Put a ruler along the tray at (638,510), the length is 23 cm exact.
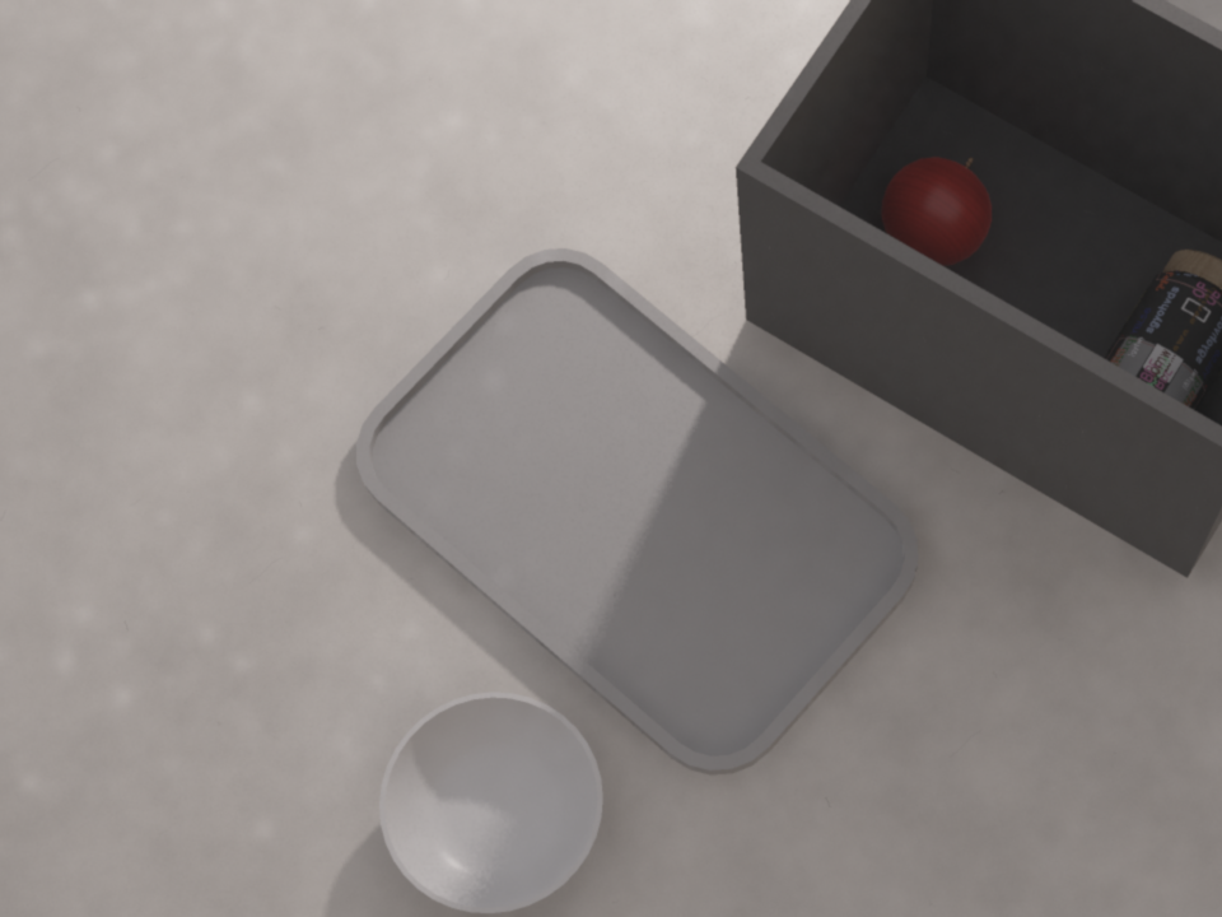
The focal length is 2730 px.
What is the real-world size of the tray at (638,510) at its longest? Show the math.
Real size: about 23.0 cm (given)
So the length is 23.0 cm.
